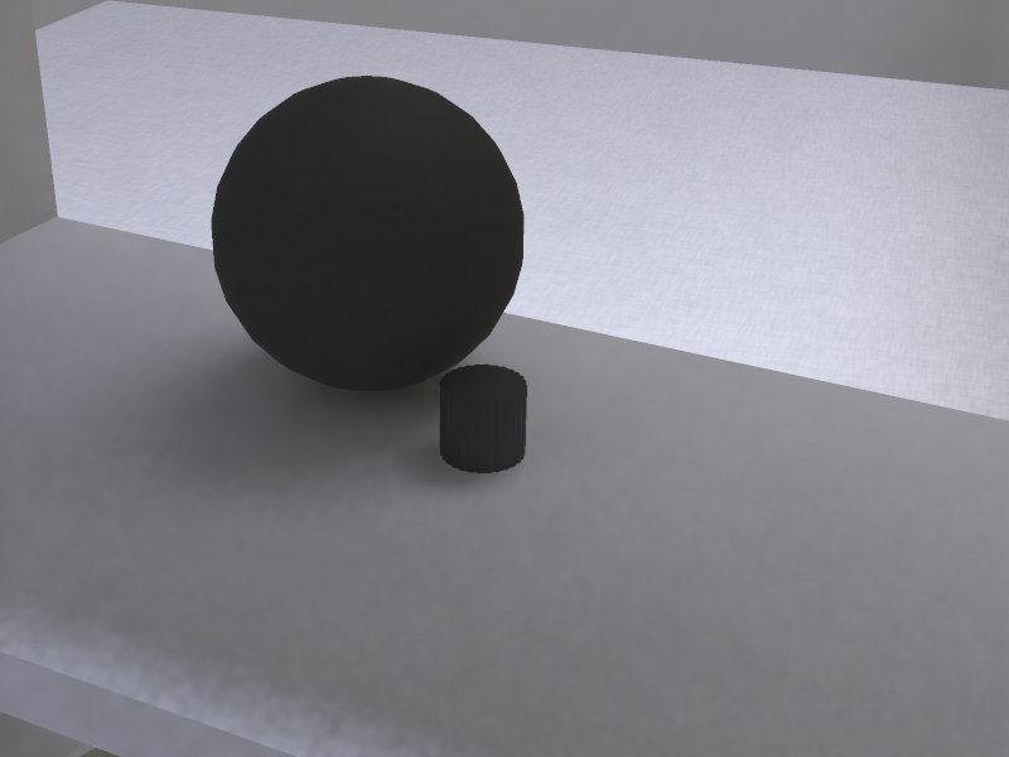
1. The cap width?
1.7 centimetres
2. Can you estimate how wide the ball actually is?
6.4 centimetres
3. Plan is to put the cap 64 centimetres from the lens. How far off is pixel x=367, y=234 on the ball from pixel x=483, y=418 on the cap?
4.2 centimetres
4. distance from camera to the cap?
30.2 centimetres
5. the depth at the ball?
29.7 centimetres
